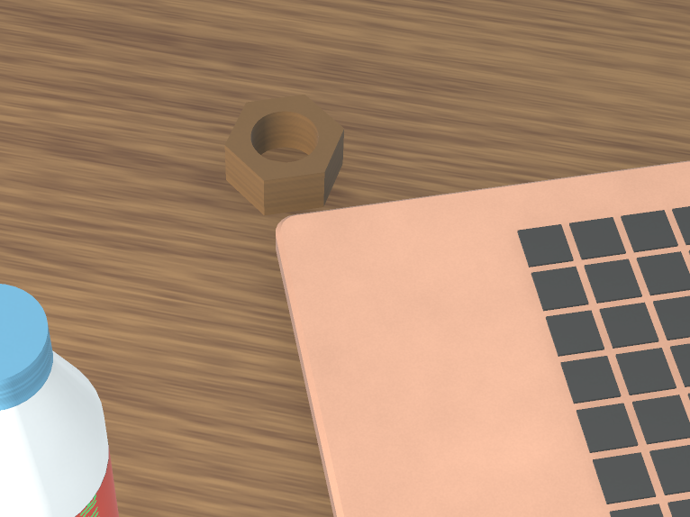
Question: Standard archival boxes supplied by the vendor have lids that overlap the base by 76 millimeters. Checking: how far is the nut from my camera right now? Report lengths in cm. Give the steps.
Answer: Physical span ≈ 4.4 cm
Edges: (225, 162), (343, 147)
Span in the image = √((343 - 225)² + (162 - 147)²) = 119 px
Focal length ≈ 1780 px
Depth = focal length · physical span / span in the image = 1780 · 4.4 / 119 = 65.8 cm
